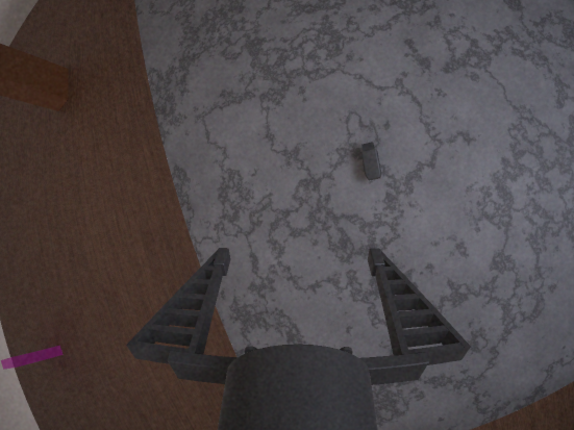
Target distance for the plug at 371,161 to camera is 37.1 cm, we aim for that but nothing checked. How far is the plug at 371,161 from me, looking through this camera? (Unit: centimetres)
36.1 cm

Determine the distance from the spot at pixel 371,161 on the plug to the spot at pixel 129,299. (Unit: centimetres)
152.8 cm

